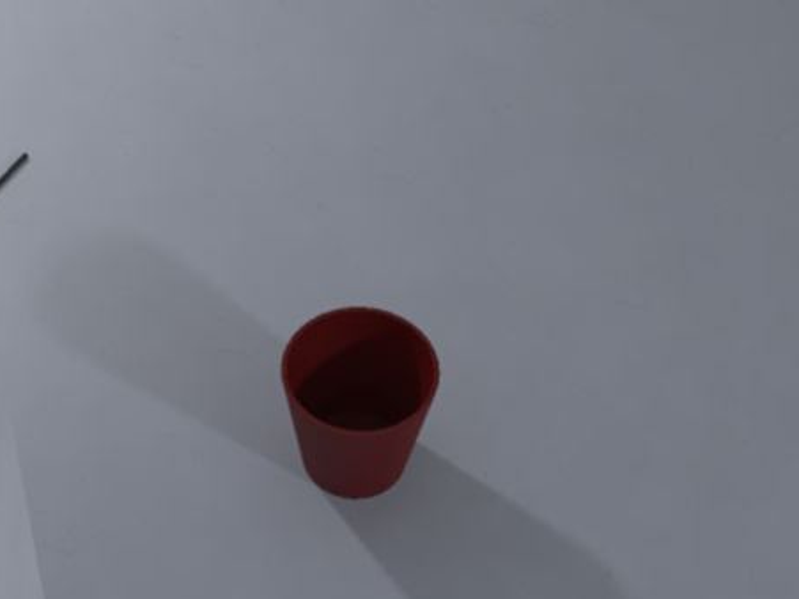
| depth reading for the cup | 1.2m |
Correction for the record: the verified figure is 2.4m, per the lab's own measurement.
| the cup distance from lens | 2.4m |
